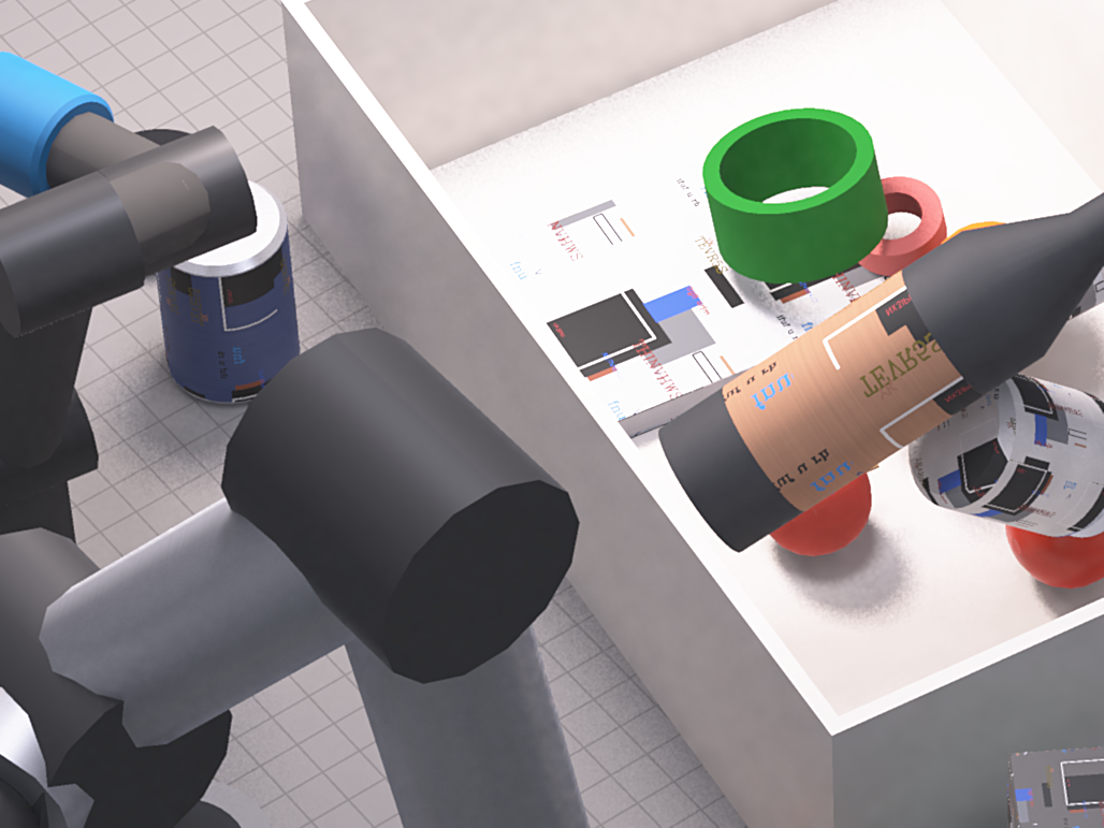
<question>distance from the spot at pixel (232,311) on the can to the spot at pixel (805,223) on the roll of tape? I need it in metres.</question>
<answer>0.31m</answer>
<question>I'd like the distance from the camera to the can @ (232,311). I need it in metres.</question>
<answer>3.82m</answer>
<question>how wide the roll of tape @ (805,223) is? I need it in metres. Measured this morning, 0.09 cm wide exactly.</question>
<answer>Roughly 0.09m. The 0.09 cm figure must have the wrong number or unit.</answer>
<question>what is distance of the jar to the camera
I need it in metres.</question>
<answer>3.6m</answer>
